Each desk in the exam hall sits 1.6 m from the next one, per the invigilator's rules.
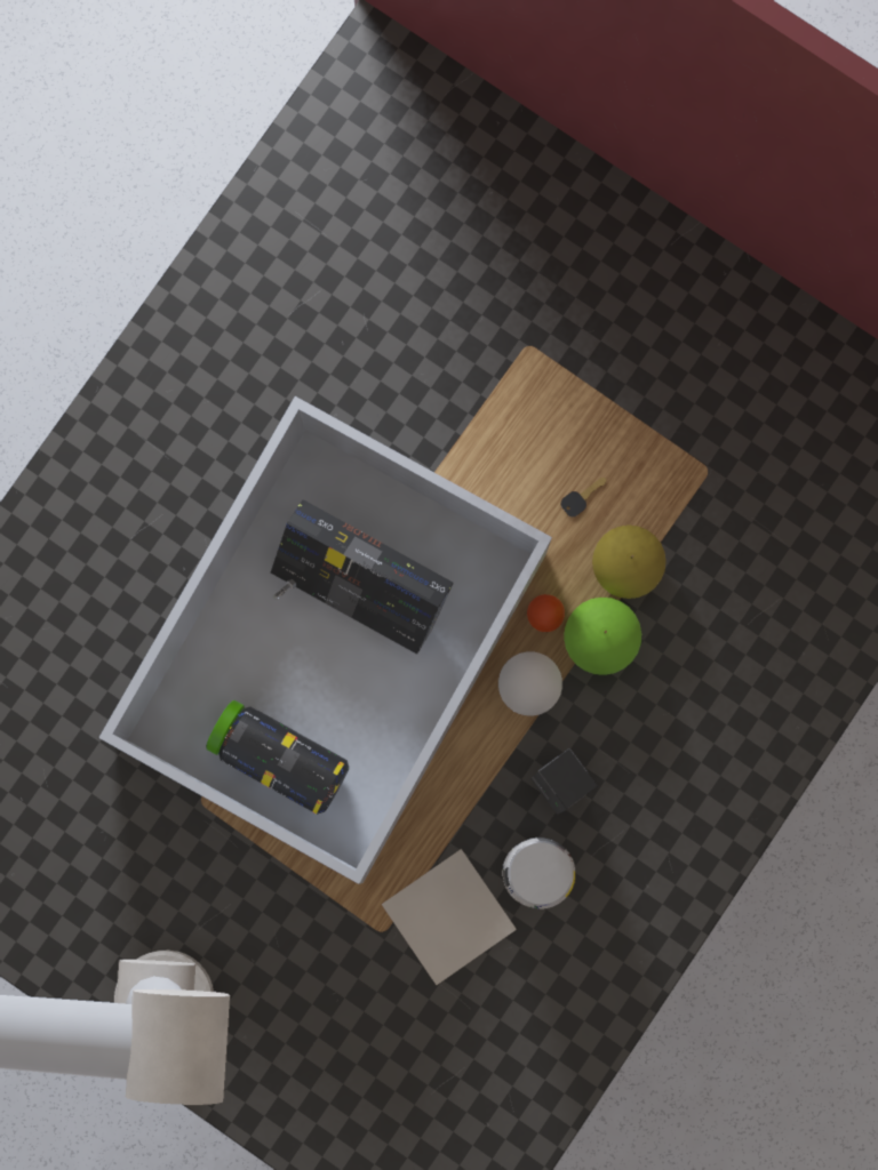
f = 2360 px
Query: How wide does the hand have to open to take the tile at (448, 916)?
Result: 0.1 m
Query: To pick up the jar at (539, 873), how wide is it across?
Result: 0.07 m
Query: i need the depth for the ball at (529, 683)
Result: 2.43 m
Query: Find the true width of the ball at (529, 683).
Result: 0.07 m
